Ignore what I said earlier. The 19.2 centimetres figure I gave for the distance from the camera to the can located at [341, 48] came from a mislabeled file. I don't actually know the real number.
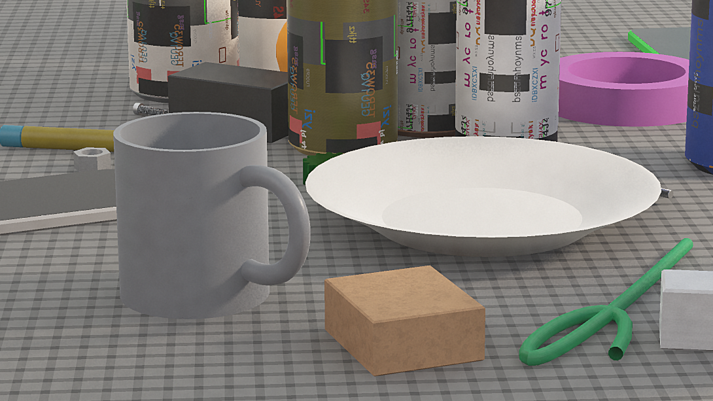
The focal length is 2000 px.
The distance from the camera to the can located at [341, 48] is 116.4 centimetres.
